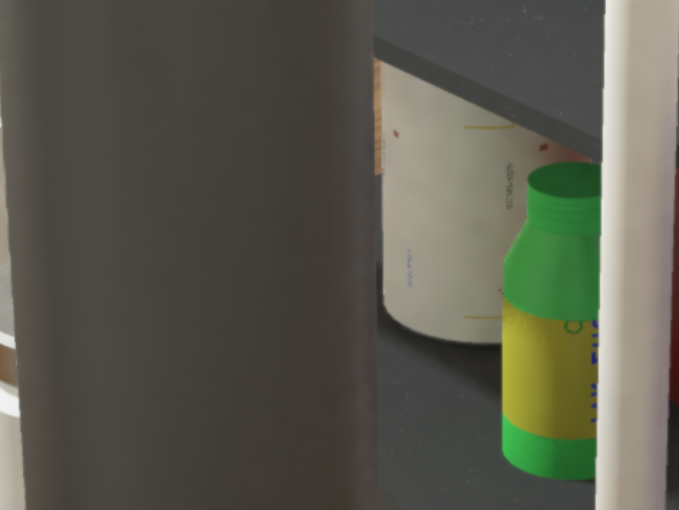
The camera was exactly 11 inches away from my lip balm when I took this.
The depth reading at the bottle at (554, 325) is 42.6 inches.
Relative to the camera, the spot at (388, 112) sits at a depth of 46.4 inches.
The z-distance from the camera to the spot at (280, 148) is 25.5 inches.
